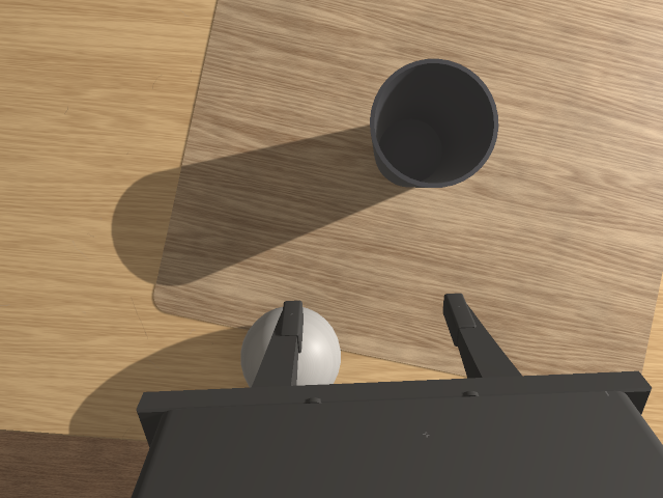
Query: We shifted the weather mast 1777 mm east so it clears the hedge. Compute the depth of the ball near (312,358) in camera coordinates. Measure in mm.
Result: 324
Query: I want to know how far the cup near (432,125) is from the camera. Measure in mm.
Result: 389
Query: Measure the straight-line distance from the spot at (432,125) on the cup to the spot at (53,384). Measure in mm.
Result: 374
